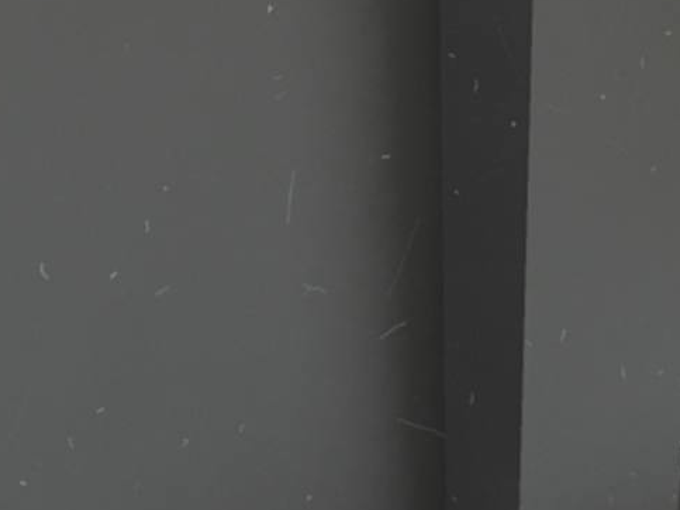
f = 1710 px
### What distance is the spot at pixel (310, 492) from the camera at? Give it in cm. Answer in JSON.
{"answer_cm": 36.8}

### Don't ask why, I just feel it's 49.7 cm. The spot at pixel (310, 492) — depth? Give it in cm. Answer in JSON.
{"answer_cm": 36.8}

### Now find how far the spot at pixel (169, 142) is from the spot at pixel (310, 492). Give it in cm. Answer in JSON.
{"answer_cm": 10.3}

